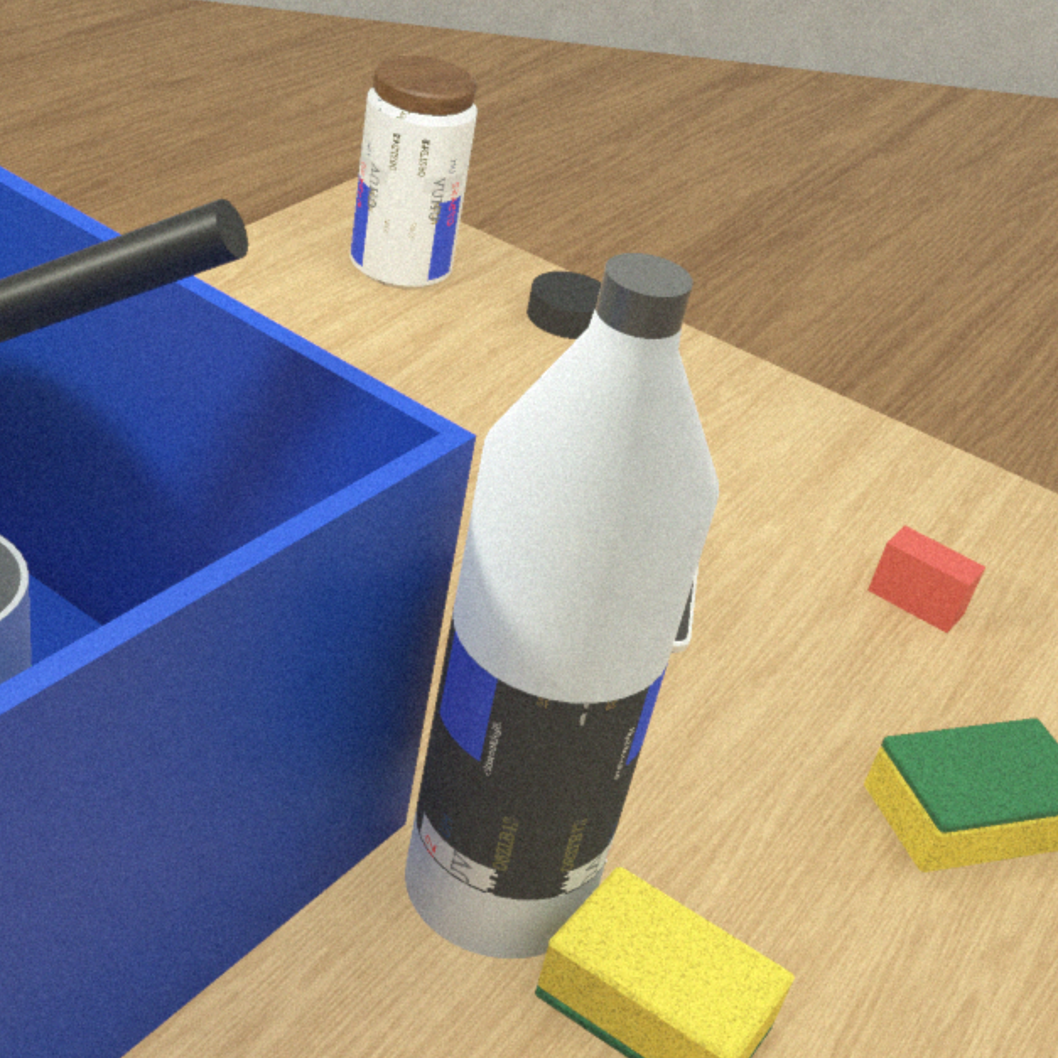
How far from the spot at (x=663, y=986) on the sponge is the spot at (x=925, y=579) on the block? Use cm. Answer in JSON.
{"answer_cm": 37}
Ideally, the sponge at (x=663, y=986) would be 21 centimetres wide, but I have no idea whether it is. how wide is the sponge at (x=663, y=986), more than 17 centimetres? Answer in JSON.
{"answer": false}
